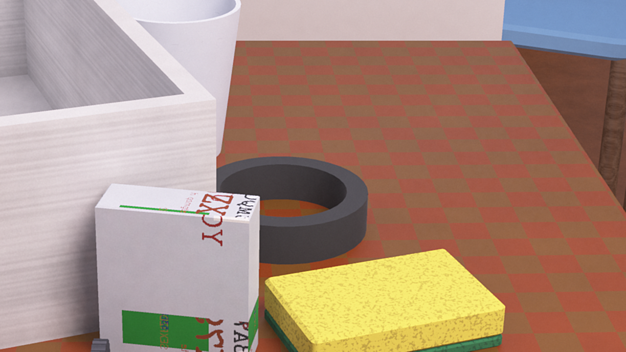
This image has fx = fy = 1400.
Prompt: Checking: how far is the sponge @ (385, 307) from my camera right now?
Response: 0.71m

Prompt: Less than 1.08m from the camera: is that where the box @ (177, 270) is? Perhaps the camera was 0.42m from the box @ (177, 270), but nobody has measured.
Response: yep

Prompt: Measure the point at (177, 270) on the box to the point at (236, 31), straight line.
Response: 0.27m

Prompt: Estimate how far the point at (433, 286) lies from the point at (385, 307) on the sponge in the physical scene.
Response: 0.03m

